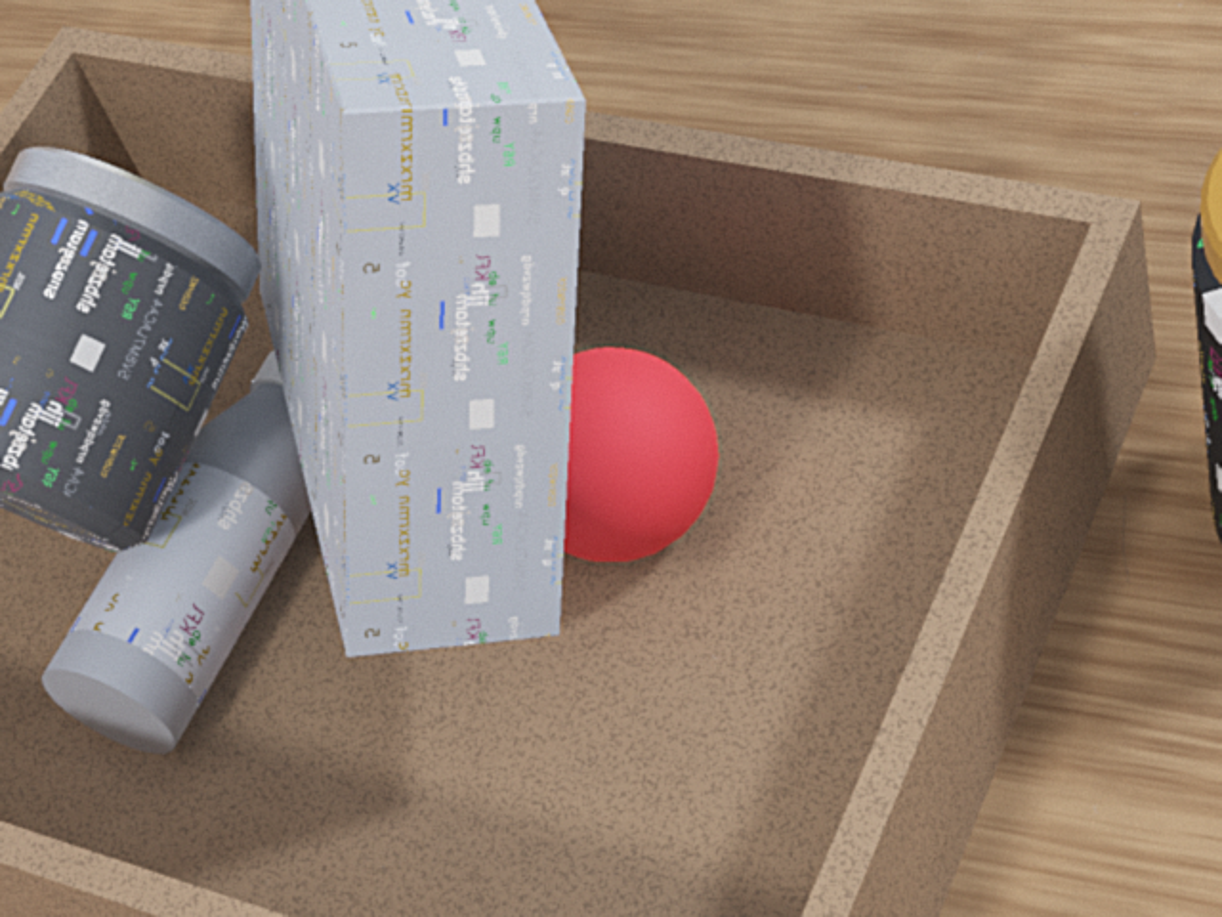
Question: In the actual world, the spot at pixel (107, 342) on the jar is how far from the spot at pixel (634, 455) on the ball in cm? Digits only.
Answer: 15.9

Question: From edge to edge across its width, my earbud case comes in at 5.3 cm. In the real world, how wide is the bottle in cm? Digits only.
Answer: 4

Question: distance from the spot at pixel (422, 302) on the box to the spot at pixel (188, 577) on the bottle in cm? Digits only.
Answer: 18.1

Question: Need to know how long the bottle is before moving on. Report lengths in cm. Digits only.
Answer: 11.9

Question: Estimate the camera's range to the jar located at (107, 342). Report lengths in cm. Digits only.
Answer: 74.1

